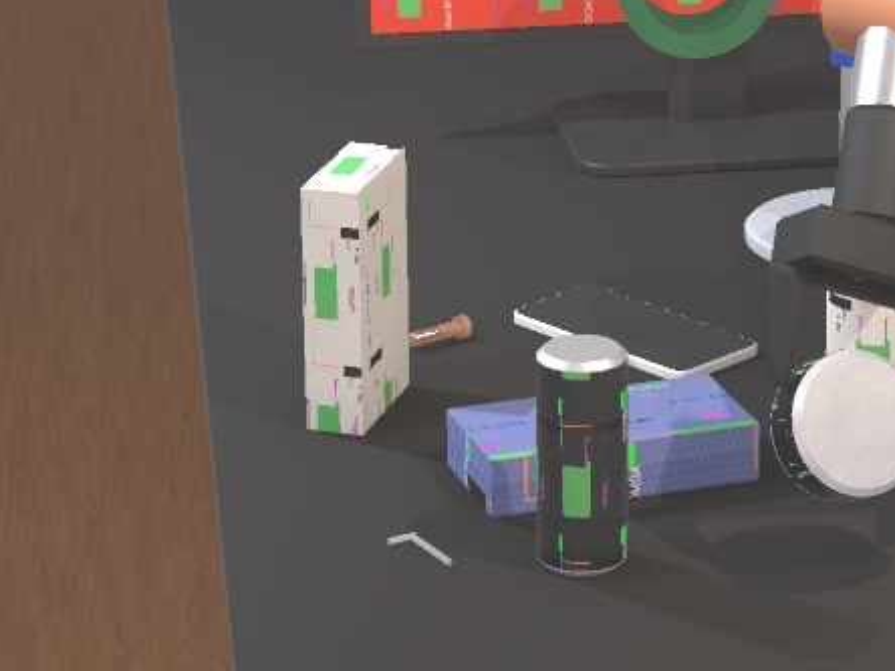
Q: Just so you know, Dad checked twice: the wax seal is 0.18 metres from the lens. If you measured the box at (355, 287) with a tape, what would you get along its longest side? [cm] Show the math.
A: Distance from the camera ≈ 293.5 cm
Edges: (352, 144), (357, 434)
Size in the image = √((357 − 352)² + (434 − 144)²) = 290 px
Focal length ≈ 4670 px
Actual size = distance from the camera × size in the image ÷ focal length = 293.5 × 290 ÷ 4670 = 18.2 cm
